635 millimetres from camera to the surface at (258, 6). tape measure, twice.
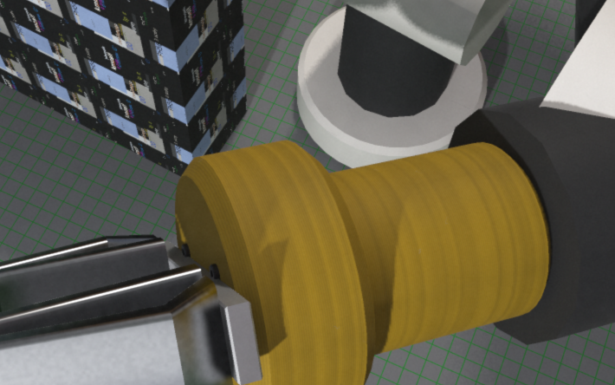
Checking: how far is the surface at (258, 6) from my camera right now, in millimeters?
635 millimetres, as you mentioned.
